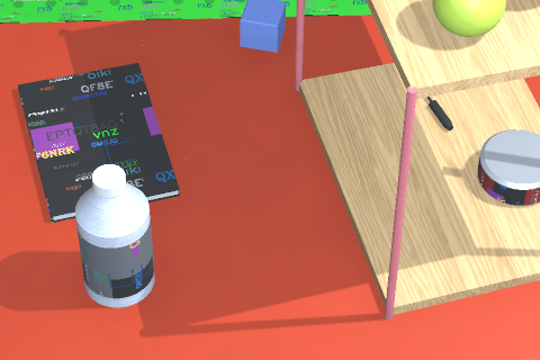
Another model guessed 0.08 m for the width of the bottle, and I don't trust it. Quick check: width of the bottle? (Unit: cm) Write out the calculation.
Depth: about 146.6 cm
Edges: (79, 239), (150, 232)
Apparent size = sqrt((150 - 79)^2 + (239 - 232)^2) = 71 px
Focal length: about 1560 px
Real size = depth * apparent size / focal length = 146.6 * 71 / 1560 = 6.7 cm
